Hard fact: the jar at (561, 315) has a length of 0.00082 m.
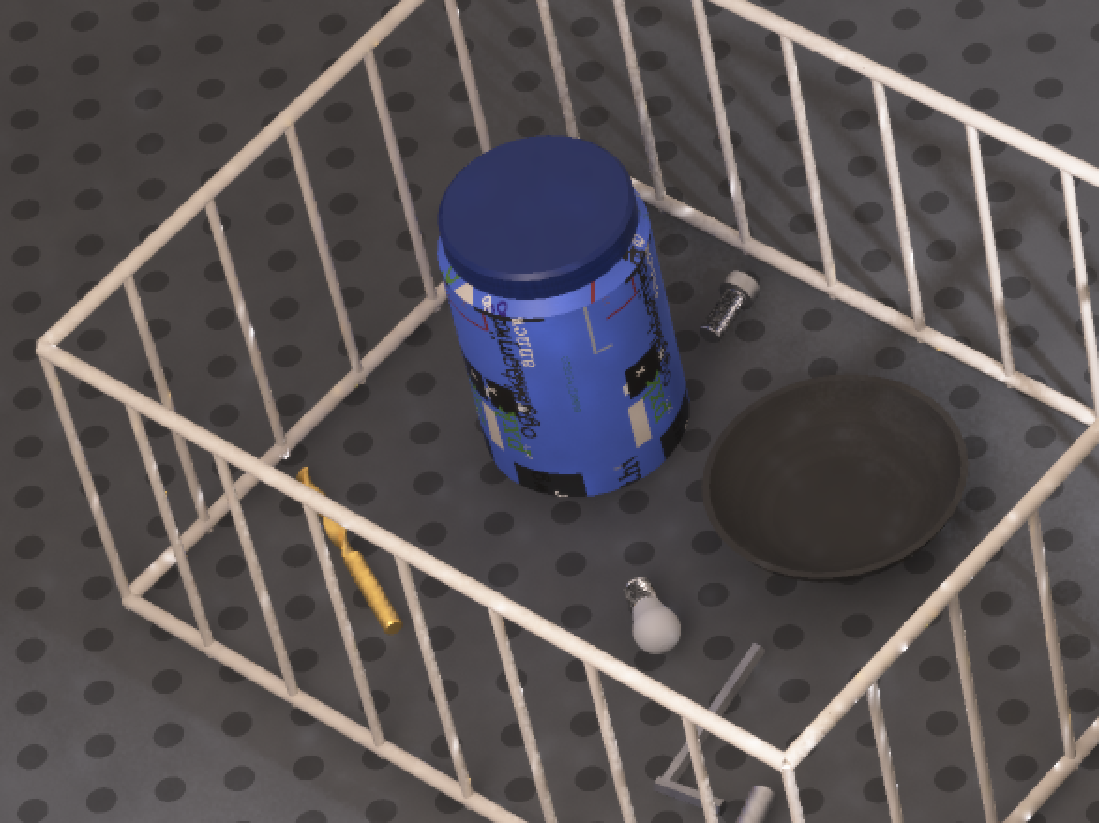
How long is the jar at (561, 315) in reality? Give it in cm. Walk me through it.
0.00082 m can't be right, so I'll go by the picture.
Depth ≈ 239.1 cm
Endpoints: (518, 139), (606, 492)
Span in the image = √((606 - 518)² + (492 - 139)²) = 364 px
Focal length ≈ 5930 px
True span = depth × span in the image / focal length = 239.1 × 364 / 5930 = 14.7 cm
